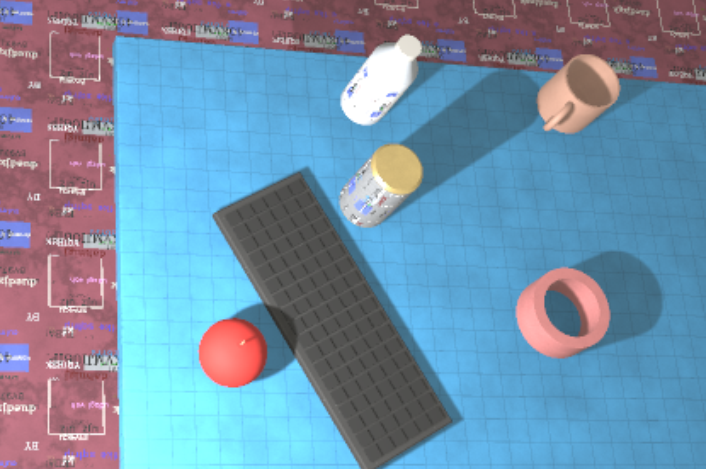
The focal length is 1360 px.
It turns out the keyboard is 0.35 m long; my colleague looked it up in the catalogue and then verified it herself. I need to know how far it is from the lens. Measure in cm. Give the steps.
Physical size = 35.0 cm, as given
Edges: (257, 193), (408, 447)
Size in the image = √((408 - 257)² + (447 - 193)²) = 295 px
Distance from the camera = focal length × physical size / size in the image = 1360 × 35.0 / 295 = 161.4 cm
